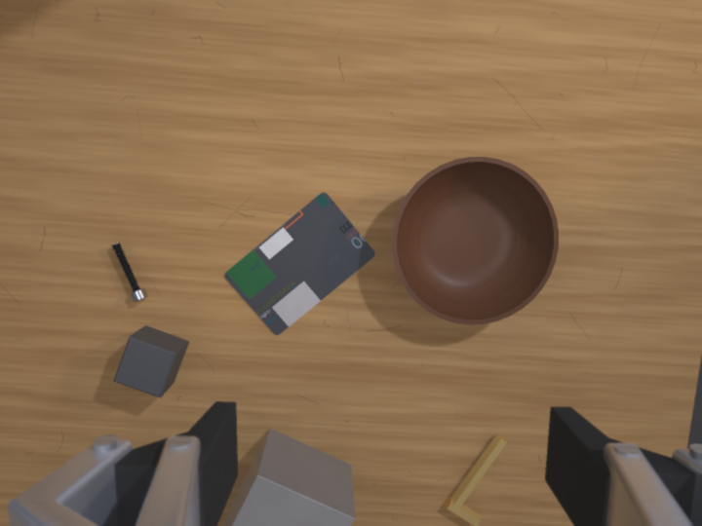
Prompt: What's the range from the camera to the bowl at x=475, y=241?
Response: 33.5cm

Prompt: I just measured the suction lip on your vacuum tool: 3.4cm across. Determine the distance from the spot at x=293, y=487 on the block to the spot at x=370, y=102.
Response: 23.7cm

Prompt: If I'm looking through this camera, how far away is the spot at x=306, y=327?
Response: 34.1cm

